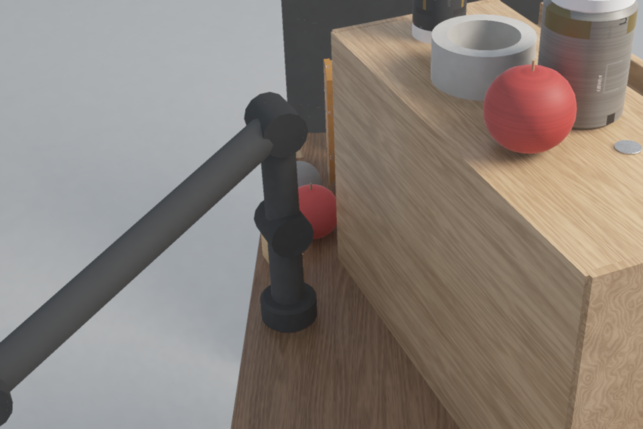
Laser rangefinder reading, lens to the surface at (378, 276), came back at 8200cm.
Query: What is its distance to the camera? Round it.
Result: I think there's been a mix-up: it looks like 122cm, not 8200cm.
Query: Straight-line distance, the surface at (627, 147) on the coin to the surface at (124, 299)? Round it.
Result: Close to 205cm.
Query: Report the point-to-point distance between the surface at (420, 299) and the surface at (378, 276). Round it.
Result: 12cm or so.
